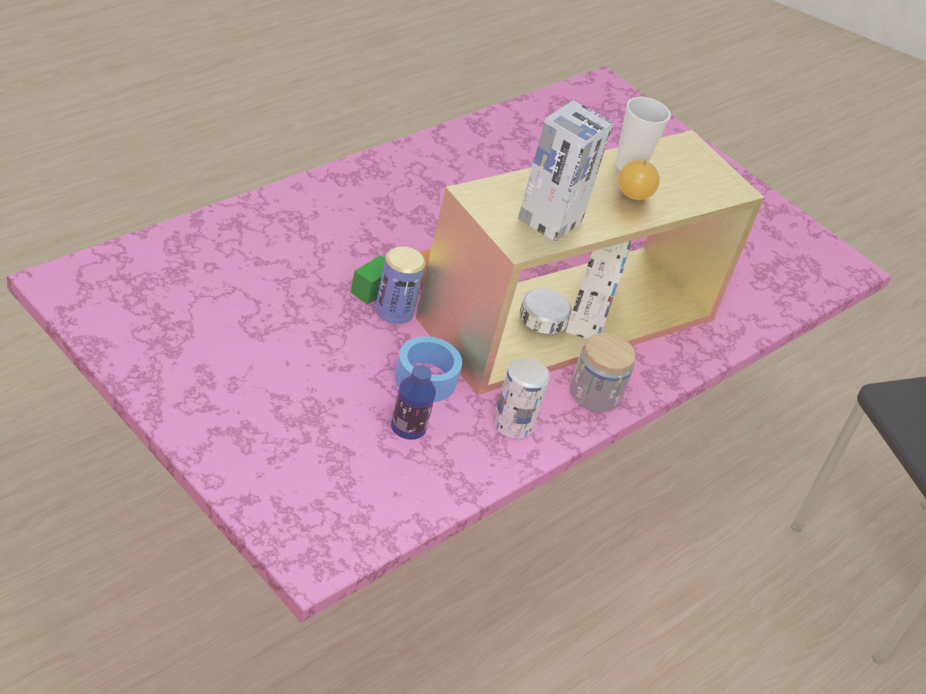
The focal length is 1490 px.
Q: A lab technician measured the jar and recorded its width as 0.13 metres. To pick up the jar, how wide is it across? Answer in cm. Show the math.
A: Physical span ~ 13.0 cm (your figure)
There's nothing to calculate: the width is 13.0 cm.
